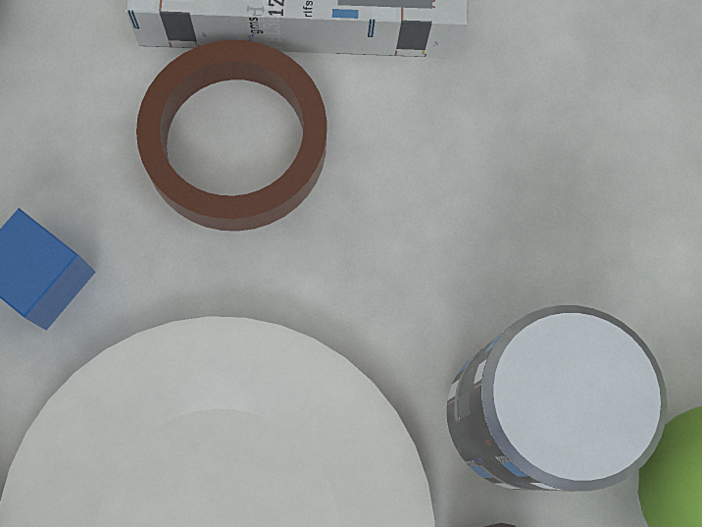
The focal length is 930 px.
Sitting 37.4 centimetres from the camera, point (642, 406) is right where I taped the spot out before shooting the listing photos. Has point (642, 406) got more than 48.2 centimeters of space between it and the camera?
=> No.
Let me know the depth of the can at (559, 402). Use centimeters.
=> 37.3 centimeters.
